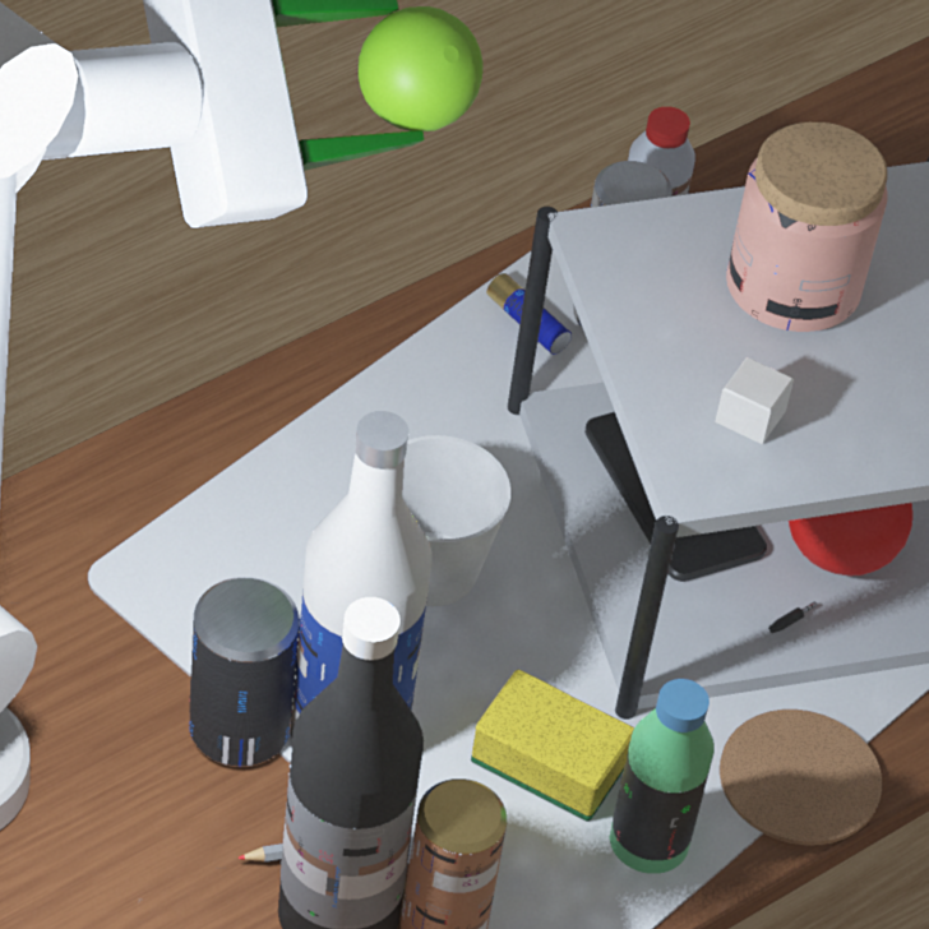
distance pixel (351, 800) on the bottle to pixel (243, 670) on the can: 0.5 ft
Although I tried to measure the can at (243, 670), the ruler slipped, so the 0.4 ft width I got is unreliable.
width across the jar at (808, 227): 0.3 ft
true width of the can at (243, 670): 0.2 ft
